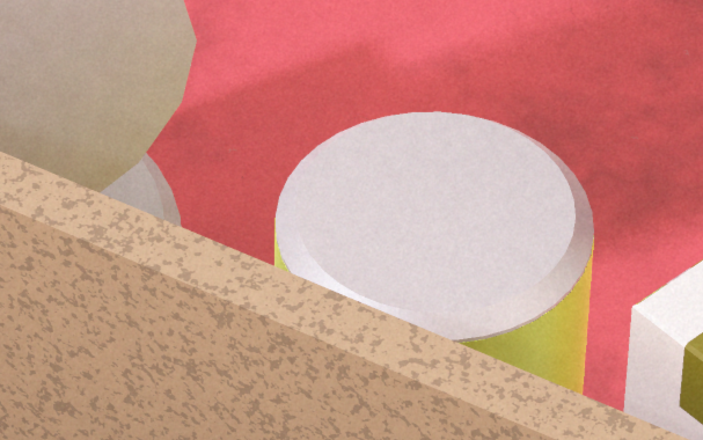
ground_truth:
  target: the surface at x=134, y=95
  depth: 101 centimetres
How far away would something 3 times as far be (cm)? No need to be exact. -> 303 centimetres.
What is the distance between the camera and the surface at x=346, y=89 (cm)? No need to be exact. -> ~113 centimetres.
